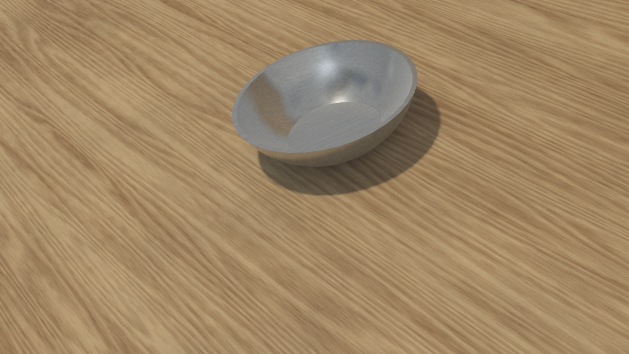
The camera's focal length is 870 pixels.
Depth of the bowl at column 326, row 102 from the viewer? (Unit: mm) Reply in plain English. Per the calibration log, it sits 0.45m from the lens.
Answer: Using the given value, 450 millimetres.
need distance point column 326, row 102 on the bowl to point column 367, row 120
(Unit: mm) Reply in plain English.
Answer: 30 millimetres
